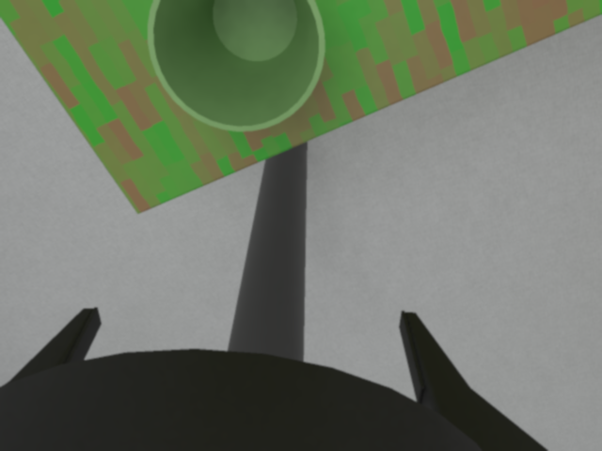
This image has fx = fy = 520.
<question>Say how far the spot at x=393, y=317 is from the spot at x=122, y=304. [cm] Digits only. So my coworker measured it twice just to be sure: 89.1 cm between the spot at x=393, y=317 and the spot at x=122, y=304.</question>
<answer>89.1</answer>
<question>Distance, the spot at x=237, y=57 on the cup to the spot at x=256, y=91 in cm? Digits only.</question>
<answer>6.4</answer>
